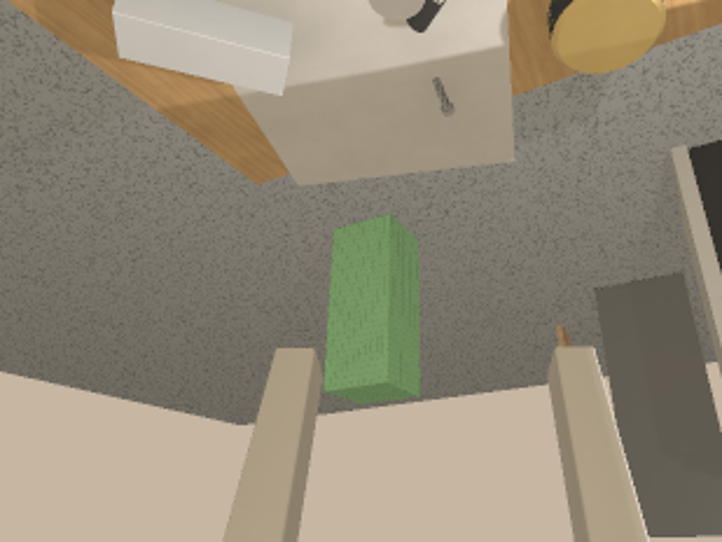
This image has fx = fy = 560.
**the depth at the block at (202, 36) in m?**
0.44 m.

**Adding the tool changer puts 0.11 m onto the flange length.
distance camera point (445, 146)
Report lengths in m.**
0.59 m.

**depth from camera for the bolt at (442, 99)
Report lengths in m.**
0.52 m.

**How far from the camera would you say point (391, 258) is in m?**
2.17 m.

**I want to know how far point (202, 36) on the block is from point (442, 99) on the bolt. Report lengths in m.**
0.21 m.

